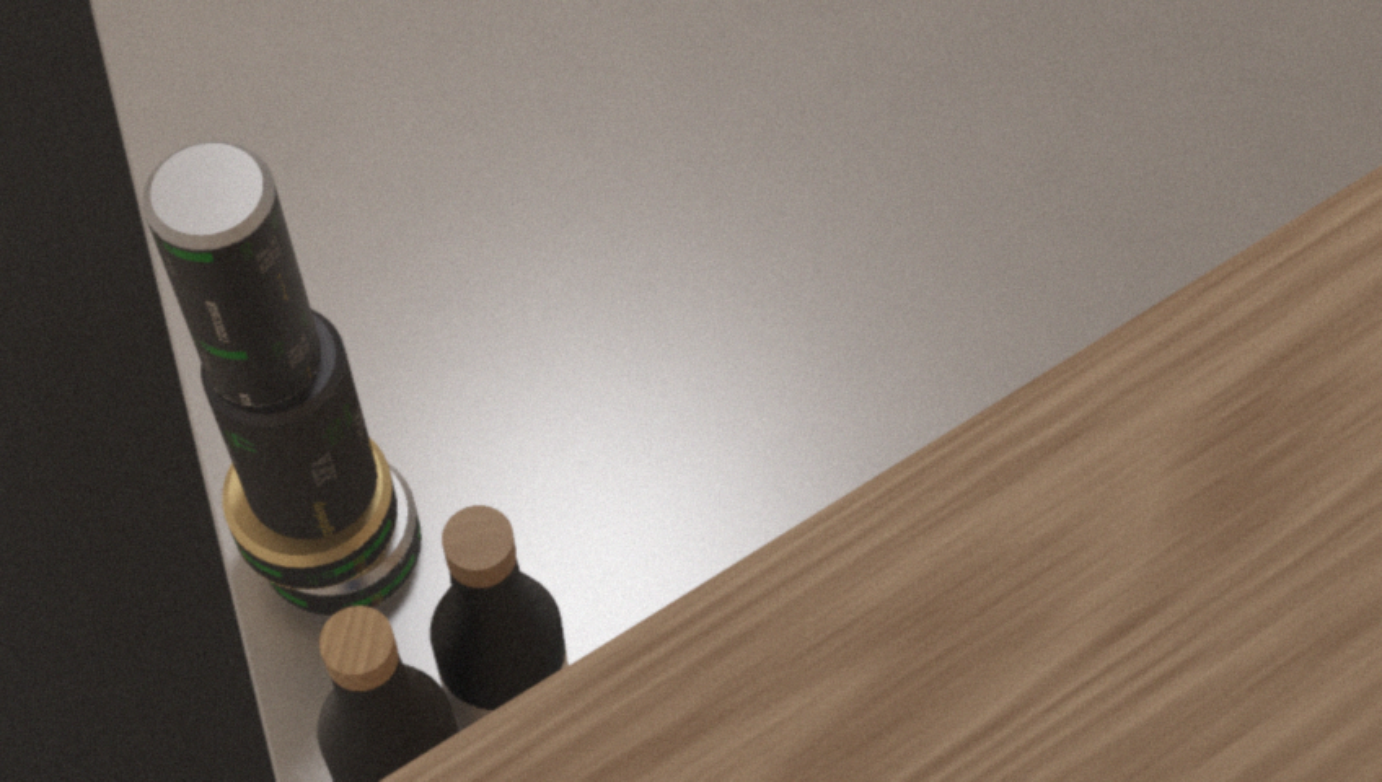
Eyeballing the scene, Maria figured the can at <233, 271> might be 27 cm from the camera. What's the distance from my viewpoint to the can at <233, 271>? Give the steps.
Physical span ≈ 5.1 cm
Opposite edges: (174, 293), (293, 254)
Span in pixels = √((293 - 174)² + (293 - 254)²) = 125 px
Focal length ≈ 2240 px
Depth = focal length · physical span / span in pixels = 2240 · 5.1 / 125 = 91.4 cm
